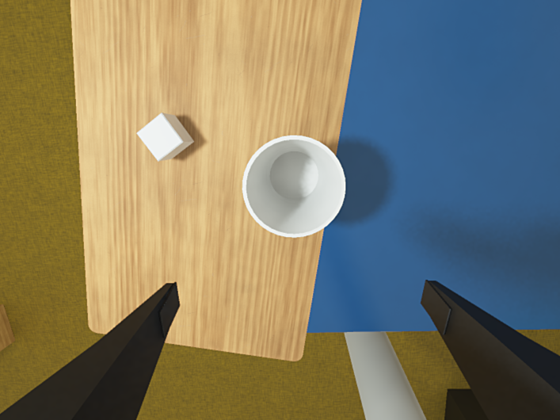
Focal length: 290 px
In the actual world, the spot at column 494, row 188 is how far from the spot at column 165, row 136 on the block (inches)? As the crow flies, the spot at column 165, row 136 on the block to the spot at column 494, row 188 is 14.1 inches.
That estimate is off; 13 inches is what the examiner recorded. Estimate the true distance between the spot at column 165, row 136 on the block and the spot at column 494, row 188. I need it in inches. The spot at column 165, row 136 on the block and the spot at column 494, row 188 are 13 inches apart.
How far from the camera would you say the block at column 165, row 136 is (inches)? The range from the camera to the block at column 165, row 136 is 10.5 inches.
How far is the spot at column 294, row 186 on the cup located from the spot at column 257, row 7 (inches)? The direct distance between the spot at column 294, row 186 on the cup and the spot at column 257, row 7 works out to 6.7 inches.
